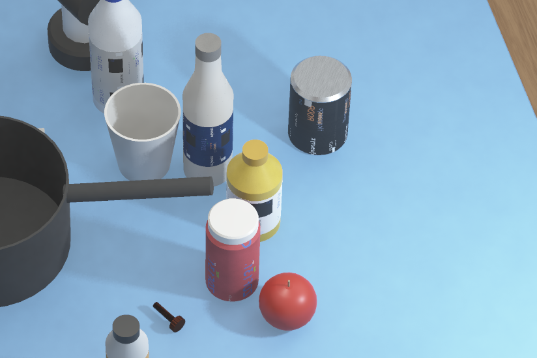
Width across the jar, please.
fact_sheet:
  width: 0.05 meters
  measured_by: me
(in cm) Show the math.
Physical size = 5.0 cm, as given
Answer: 5.0 cm
